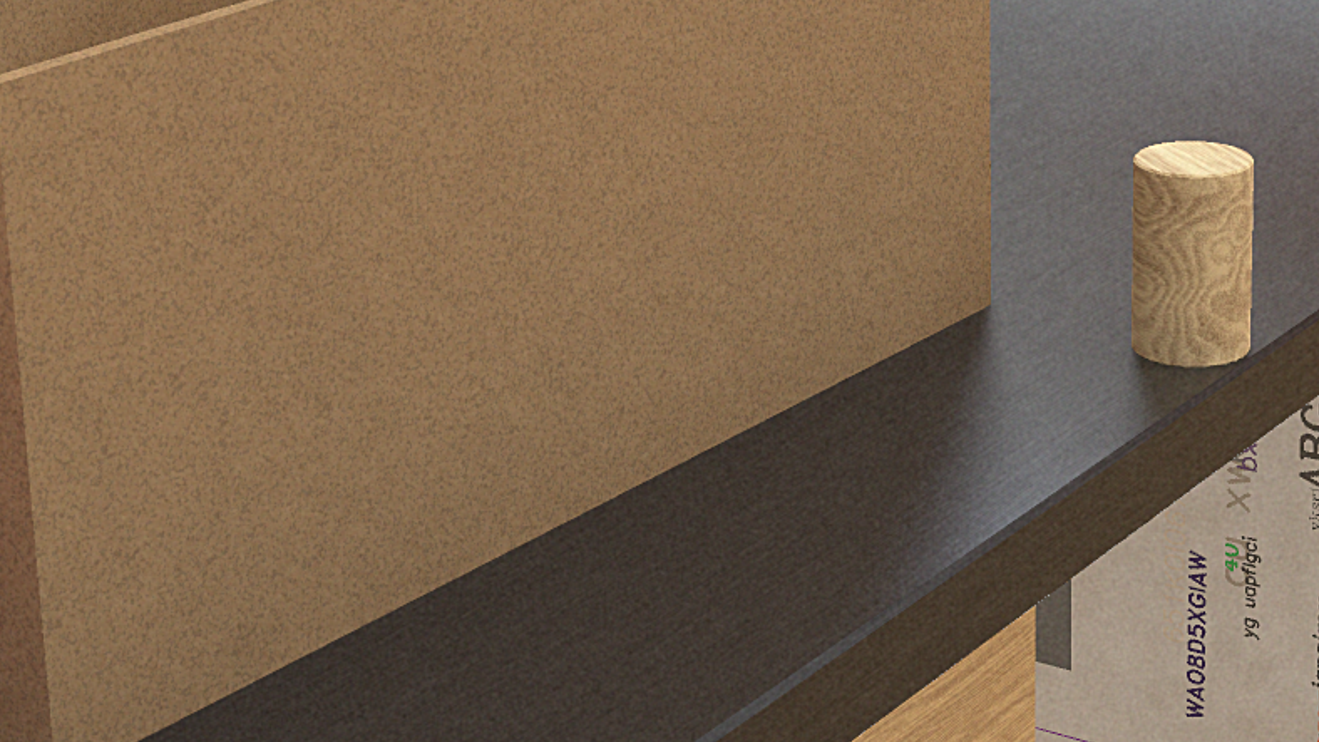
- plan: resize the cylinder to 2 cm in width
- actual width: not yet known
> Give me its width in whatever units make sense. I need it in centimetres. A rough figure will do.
Around 4 cm
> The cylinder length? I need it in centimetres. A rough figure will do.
Around 7 cm
